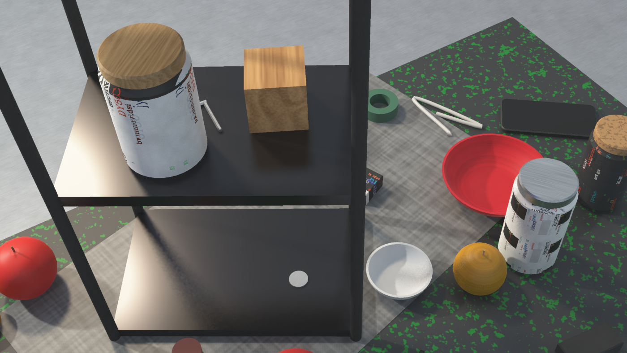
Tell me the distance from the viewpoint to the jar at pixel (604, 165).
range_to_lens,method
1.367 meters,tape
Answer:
1.367 meters
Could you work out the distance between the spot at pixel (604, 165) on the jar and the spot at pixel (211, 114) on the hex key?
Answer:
Approximately 0.716 meters
